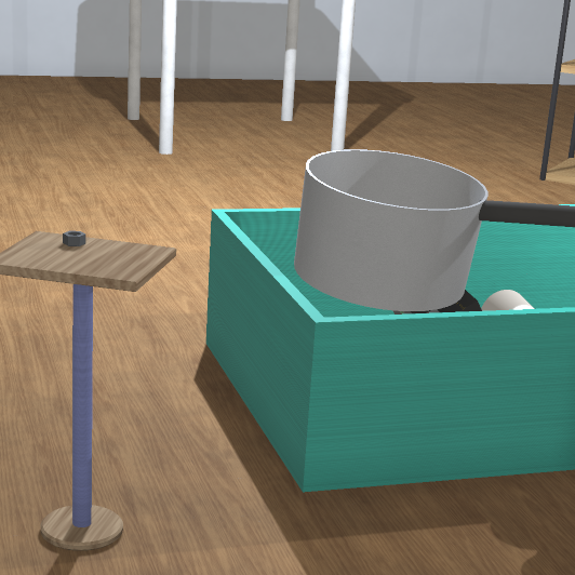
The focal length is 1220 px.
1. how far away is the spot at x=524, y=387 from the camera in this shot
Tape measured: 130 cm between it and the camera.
130 cm
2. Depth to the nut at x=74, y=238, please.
109.2 cm
